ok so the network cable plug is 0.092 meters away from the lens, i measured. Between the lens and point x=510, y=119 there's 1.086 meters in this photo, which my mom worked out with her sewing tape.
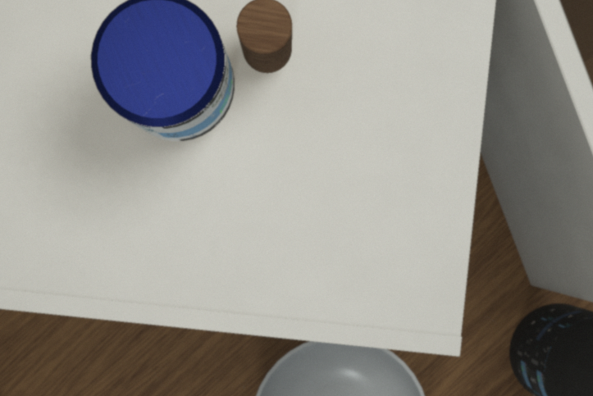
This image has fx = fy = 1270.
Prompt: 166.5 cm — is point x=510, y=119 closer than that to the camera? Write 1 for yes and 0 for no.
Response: 1

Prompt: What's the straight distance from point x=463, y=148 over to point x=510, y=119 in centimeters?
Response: 24.2 cm

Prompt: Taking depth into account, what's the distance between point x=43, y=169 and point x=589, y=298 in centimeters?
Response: 46.2 cm

